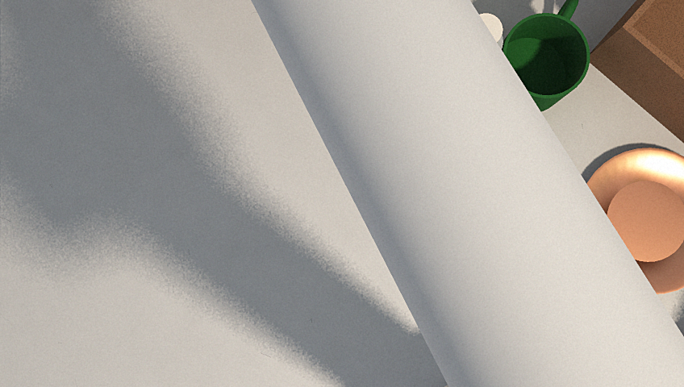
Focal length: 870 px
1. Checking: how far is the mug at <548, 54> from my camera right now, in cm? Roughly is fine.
90
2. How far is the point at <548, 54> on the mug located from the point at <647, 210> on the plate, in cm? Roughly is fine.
19
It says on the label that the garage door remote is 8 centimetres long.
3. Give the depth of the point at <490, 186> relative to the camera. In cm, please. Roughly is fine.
28
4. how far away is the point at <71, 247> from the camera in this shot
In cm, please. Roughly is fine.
89
